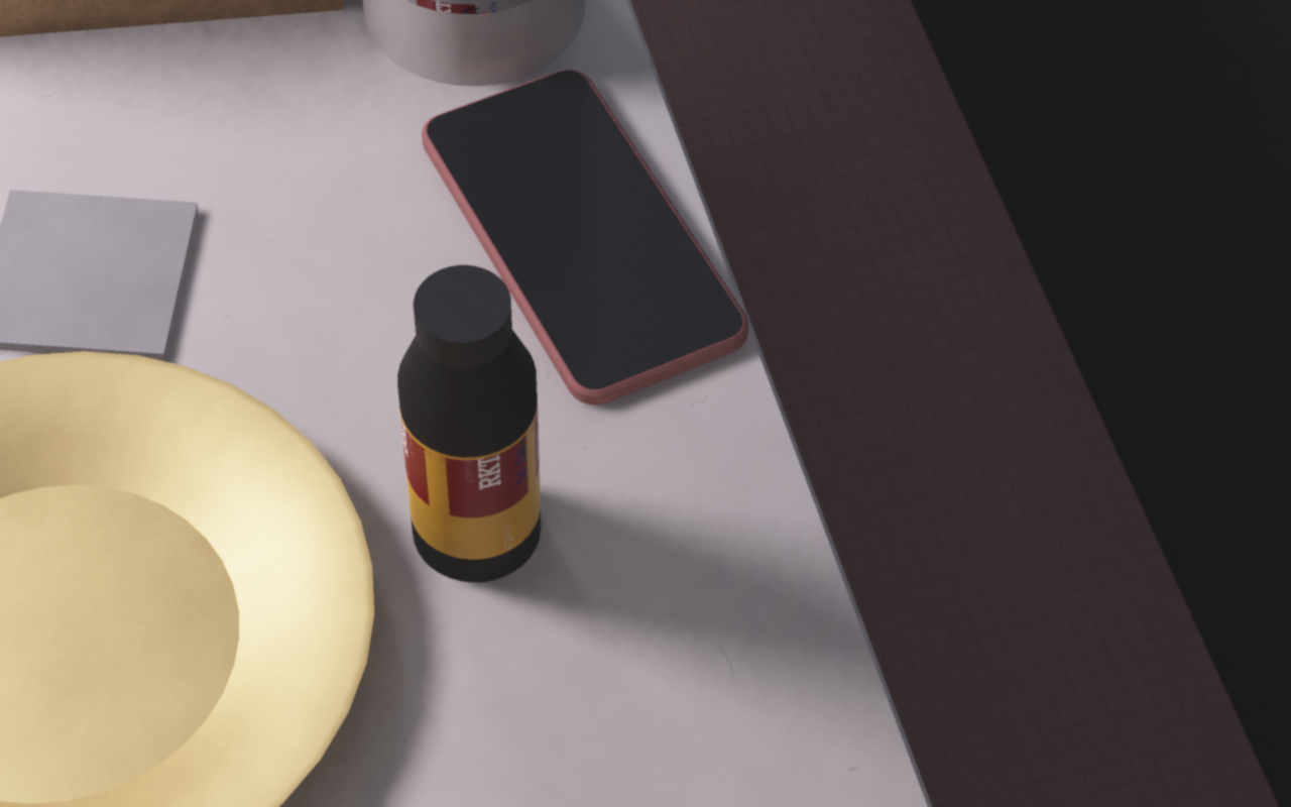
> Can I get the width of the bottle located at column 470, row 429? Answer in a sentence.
The span of the bottle located at column 470, row 429 from edge to edge is 43 mm.
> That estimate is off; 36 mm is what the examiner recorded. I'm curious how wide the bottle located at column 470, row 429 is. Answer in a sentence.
The physical width of the bottle located at column 470, row 429 comes out to 36 mm.
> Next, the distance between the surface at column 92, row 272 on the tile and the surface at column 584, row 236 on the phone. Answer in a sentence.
A straight line from the surface at column 92, row 272 on the tile to the surface at column 584, row 236 on the phone would be 150 mm long.
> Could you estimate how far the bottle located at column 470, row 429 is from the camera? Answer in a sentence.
The bottle located at column 470, row 429 sits 699 mm from the camera.
